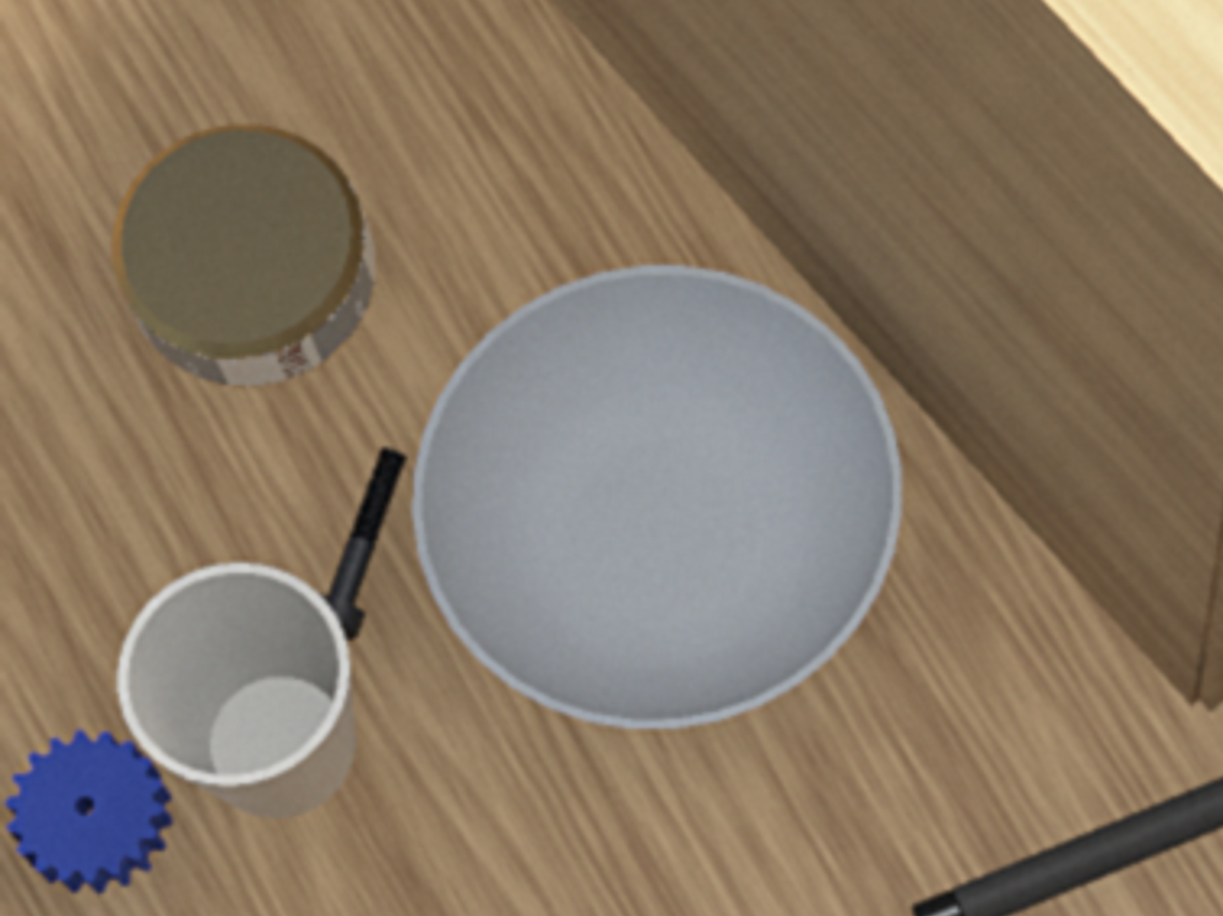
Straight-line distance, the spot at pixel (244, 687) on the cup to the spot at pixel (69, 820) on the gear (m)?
0.07 meters.
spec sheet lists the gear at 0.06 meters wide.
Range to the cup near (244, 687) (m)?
1.5 meters.
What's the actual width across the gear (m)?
0.06 meters.
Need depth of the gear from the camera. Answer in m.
1.47 meters.
